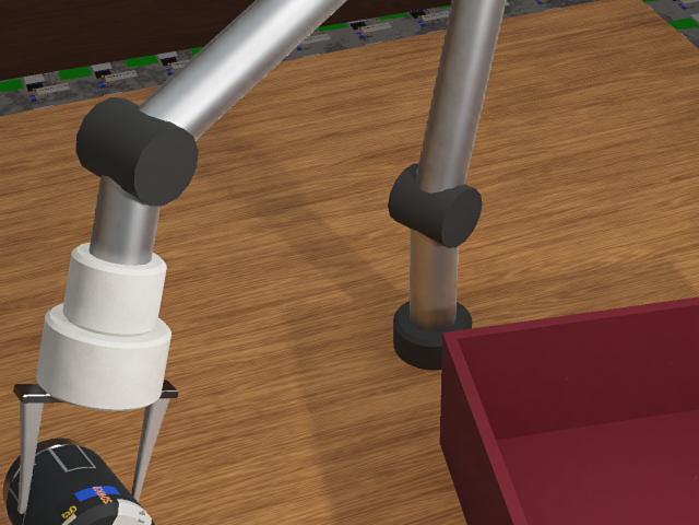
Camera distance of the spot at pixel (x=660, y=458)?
Around 108.2 centimeters.
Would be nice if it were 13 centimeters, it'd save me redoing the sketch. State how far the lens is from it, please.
Around 108.2 centimeters.
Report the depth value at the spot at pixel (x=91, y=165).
Around 84.9 centimeters.
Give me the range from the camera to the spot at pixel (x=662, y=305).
Around 105.2 centimeters.
